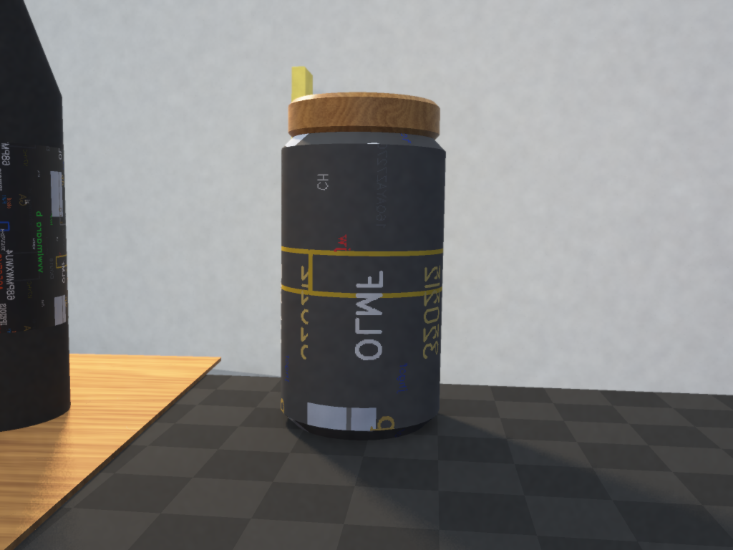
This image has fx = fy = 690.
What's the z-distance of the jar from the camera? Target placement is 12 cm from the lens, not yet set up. ~26.6 cm
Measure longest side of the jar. ~13.7 cm
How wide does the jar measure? ~6.7 cm
